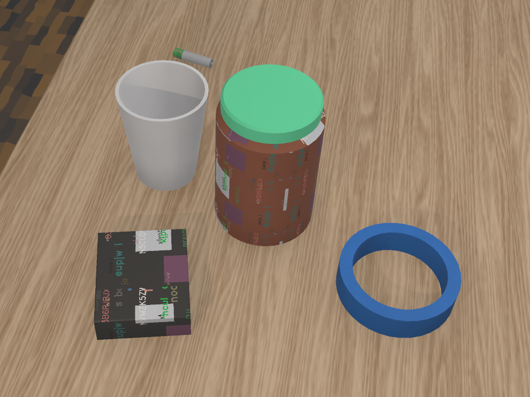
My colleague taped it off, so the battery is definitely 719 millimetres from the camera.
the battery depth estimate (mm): 719
